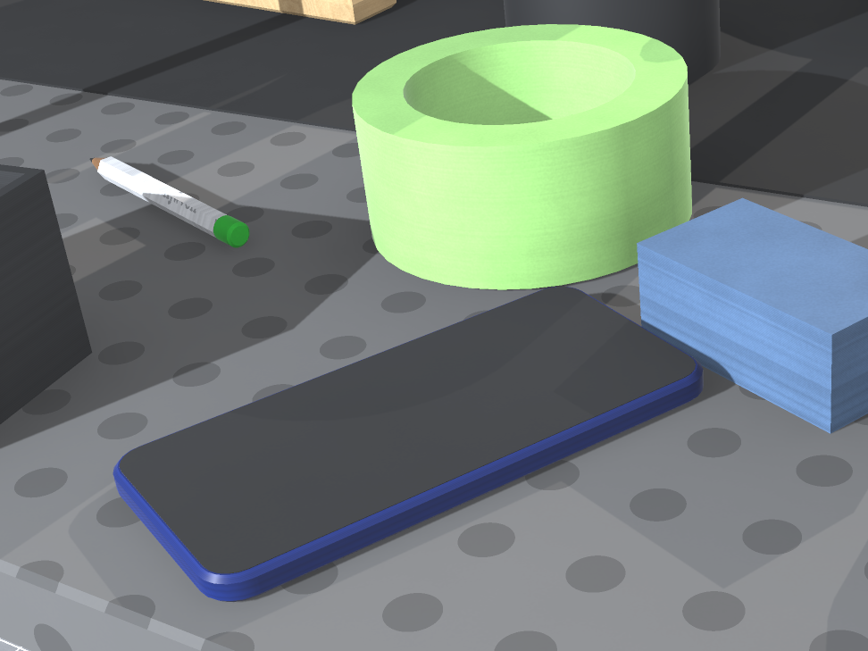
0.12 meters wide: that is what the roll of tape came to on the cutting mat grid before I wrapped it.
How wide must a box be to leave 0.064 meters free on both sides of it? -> 0.248 meters.
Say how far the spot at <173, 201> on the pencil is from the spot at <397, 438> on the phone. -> Around 0.219 meters.
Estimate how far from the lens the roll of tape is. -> Around 0.551 meters.
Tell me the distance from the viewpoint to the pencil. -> Around 0.649 meters.
